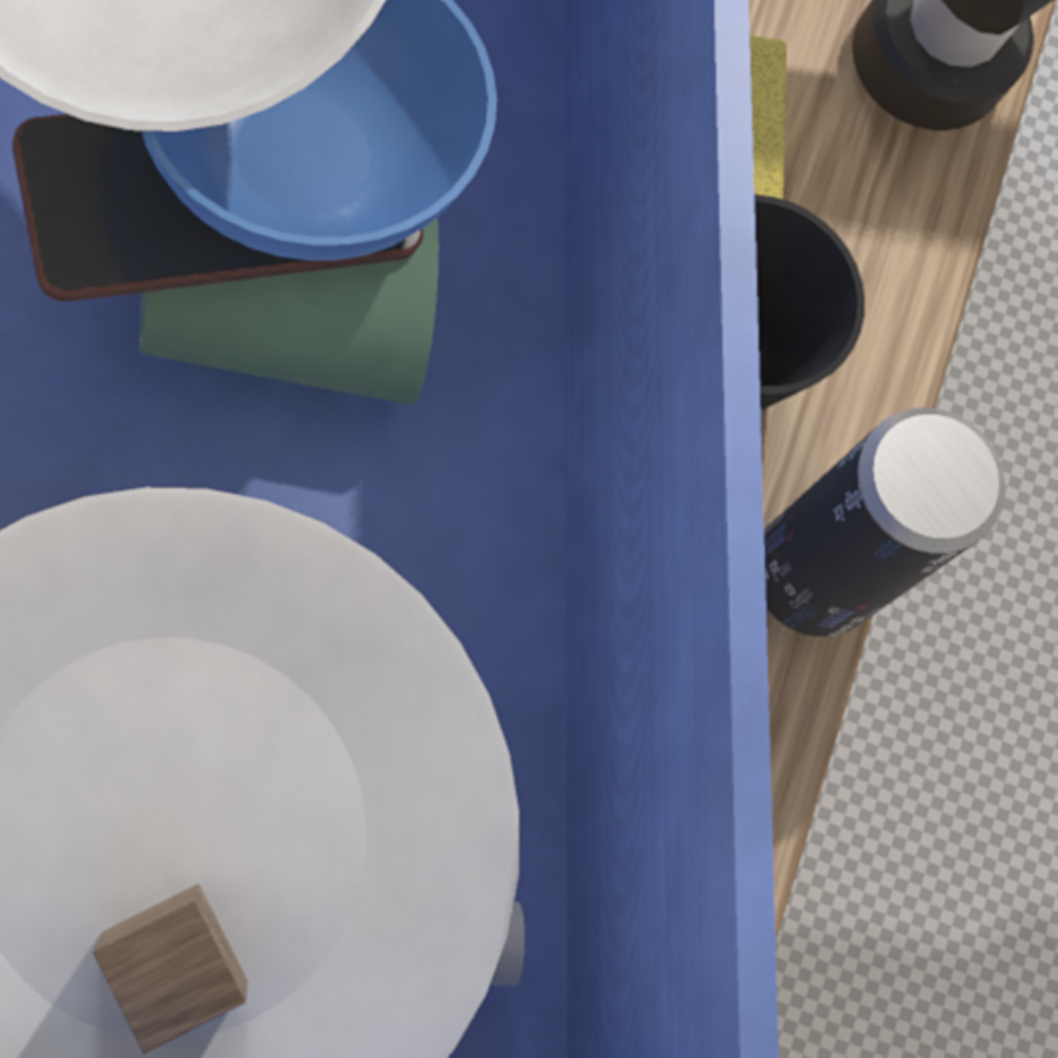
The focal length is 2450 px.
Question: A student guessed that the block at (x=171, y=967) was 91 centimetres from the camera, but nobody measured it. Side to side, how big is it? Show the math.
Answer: Depth ≈ 78.5 cm
Opposite edges: (114, 996), (227, 940)
Size in the image = √((227 − 114)² + (996 − 940)²) = 126 px
True size = depth × size in the image ÷ focal length = 78.5 × 126 ÷ 2450 = 4.0 cm
